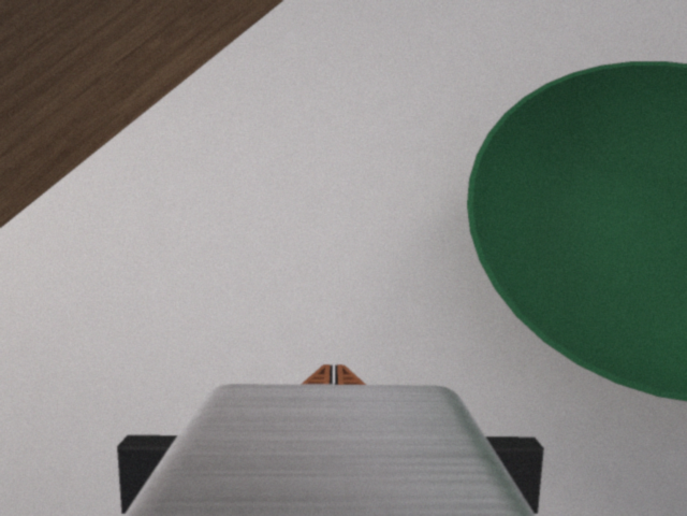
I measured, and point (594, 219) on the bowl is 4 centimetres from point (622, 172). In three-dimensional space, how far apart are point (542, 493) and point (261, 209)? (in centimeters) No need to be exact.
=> 25 centimetres.
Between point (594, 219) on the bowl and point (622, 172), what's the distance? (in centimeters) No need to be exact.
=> 4 centimetres.
